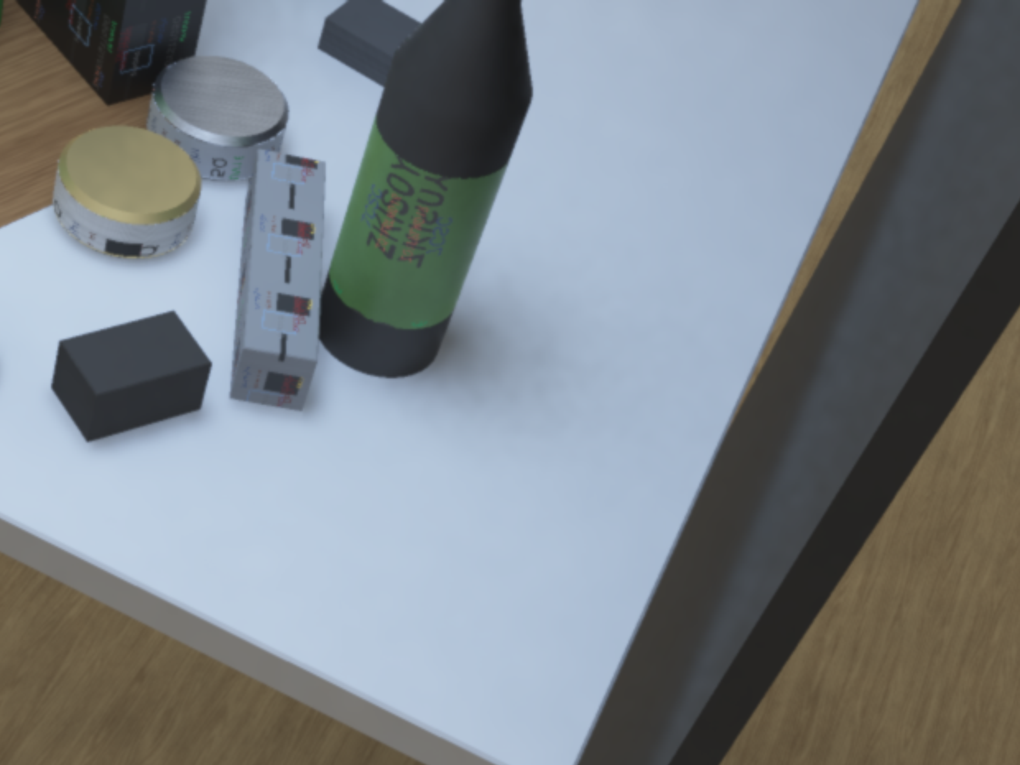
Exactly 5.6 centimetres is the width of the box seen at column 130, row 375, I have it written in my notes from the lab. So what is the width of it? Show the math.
True span = 5.6 cm (as stated)
There's nothing to calculate: the width is 5.6 cm.
